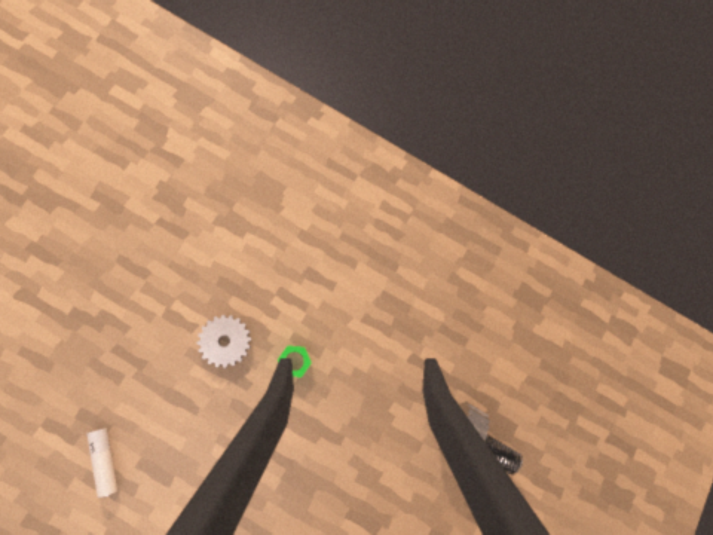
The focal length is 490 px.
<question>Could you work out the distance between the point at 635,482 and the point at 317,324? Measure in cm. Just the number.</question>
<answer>32.4</answer>
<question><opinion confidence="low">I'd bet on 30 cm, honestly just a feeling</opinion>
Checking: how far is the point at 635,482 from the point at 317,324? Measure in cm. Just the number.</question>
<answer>32.4</answer>
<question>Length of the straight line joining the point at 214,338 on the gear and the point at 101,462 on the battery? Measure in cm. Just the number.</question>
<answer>12.7</answer>
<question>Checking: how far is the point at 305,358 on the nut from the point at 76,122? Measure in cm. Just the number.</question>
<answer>30</answer>
